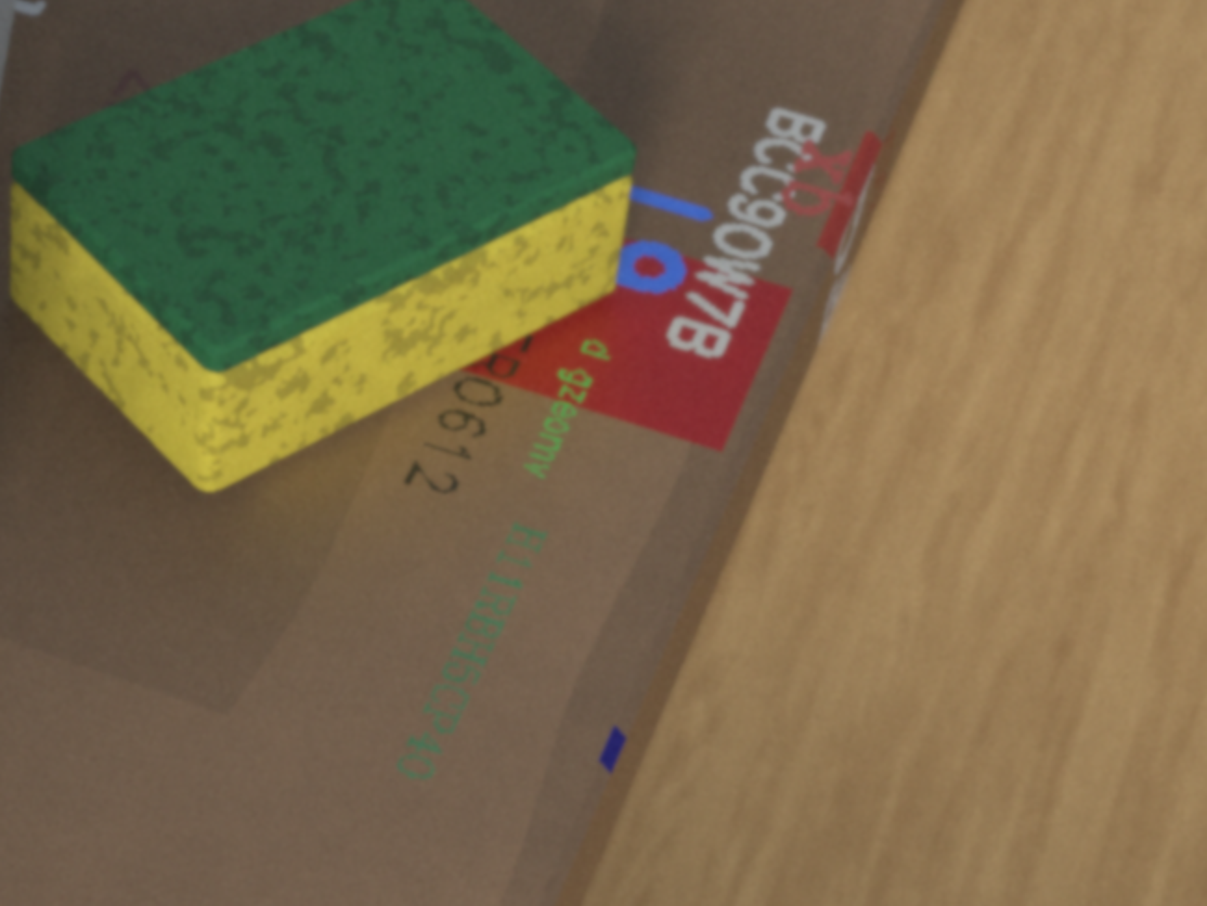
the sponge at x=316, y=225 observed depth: 61.2cm.
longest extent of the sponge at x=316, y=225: 9.5cm.
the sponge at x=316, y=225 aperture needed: 6.4cm.
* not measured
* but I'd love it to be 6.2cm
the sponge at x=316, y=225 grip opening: 6.4cm.
